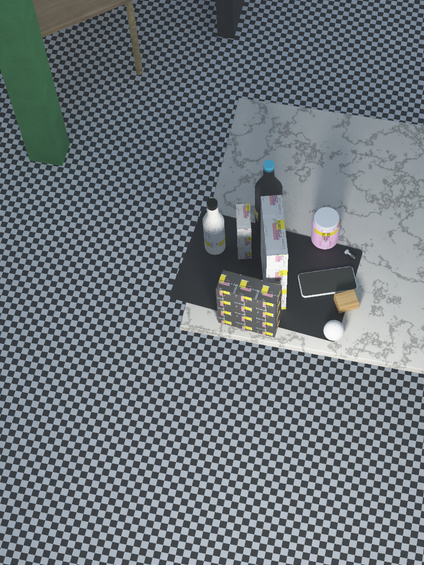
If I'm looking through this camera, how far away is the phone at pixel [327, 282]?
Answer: 3.09 m
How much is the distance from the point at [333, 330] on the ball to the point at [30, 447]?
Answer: 1.33 m
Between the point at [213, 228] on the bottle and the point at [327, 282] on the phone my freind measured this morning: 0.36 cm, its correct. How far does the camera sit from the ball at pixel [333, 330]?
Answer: 2.97 m
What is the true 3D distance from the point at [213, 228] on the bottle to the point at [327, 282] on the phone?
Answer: It looks closer to 0.36 m, so I'd double-check that 0.36 cm.
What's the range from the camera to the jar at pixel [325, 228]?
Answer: 3.05 m
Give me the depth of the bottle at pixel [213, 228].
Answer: 3.04 m
